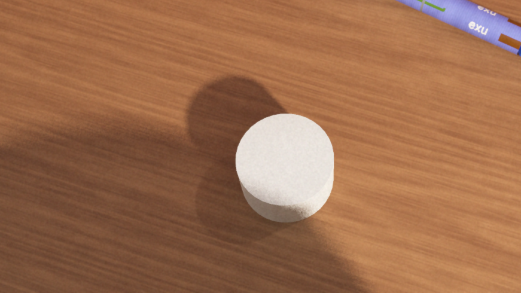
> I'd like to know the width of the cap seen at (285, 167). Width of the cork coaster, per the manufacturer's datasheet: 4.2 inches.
The cap seen at (285, 167): about 1 inch.
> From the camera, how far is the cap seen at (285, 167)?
Maybe 7.2 inches.
